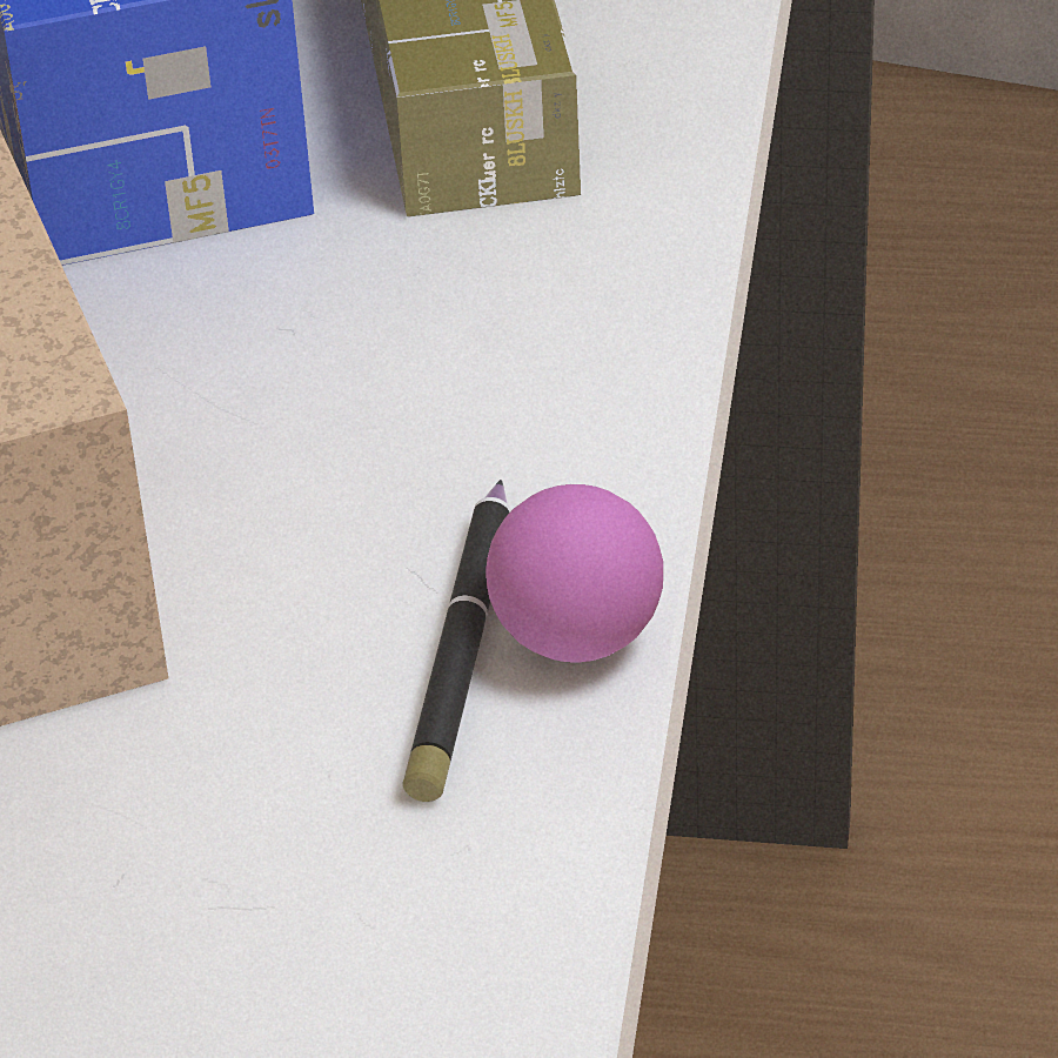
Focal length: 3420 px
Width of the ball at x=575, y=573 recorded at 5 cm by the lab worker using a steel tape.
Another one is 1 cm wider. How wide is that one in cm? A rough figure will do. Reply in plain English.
Going by the figure you gave, it's 6 cm.

